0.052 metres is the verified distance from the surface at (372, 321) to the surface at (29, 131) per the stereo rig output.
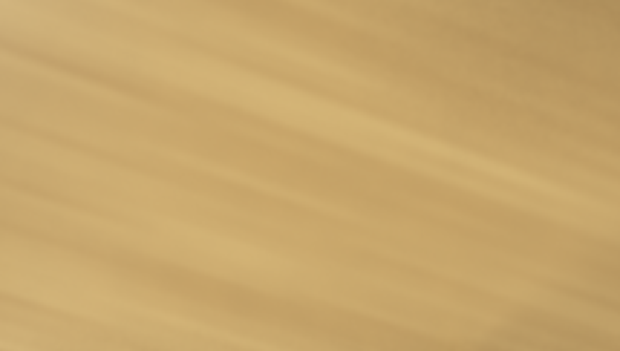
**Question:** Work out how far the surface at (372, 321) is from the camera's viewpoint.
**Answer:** 0.105 metres

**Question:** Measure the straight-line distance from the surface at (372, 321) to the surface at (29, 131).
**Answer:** 0.052 metres

